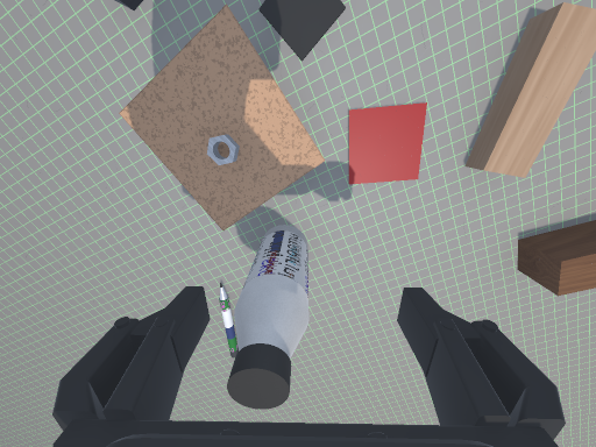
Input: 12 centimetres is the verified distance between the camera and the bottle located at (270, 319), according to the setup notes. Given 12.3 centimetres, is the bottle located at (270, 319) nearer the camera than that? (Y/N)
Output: Y
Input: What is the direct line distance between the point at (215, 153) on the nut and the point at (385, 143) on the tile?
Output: 13.8 centimetres
